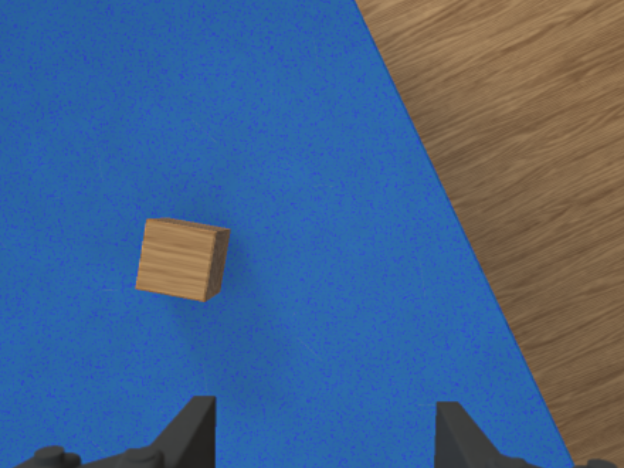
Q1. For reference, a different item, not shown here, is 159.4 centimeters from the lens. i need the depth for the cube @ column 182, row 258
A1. 35.9 centimeters

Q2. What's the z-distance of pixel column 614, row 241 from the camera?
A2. 111.7 centimeters

